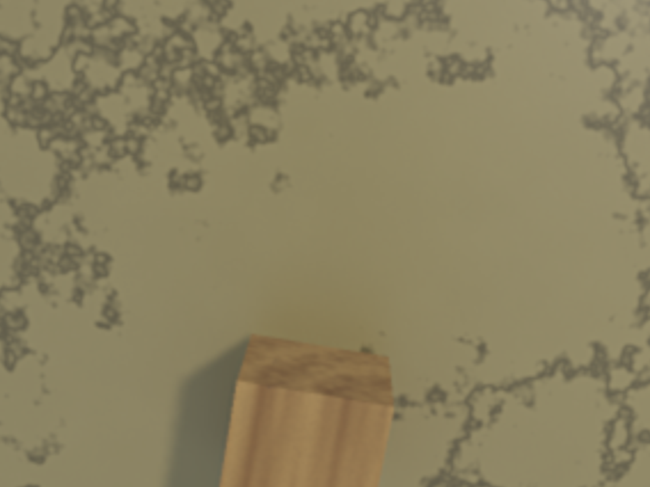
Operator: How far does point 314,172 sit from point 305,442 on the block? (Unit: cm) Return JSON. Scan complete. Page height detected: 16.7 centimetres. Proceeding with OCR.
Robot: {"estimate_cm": 5.3}
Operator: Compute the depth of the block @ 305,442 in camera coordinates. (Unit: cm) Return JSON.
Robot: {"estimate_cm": 19.7}
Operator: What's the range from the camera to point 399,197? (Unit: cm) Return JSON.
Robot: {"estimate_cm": 21.5}
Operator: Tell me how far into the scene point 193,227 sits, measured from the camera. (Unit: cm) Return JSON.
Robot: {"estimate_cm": 21.8}
